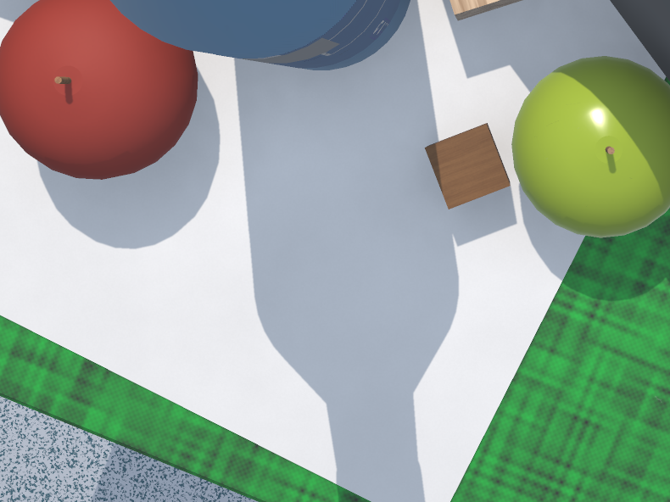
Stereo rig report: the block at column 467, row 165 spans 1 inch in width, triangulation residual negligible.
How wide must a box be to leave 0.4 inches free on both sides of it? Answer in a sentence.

That would be 1.8 inches.

